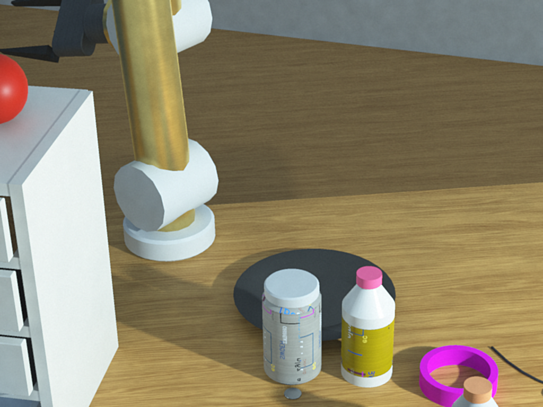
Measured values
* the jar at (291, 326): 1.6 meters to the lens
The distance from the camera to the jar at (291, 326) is 1.6 meters.
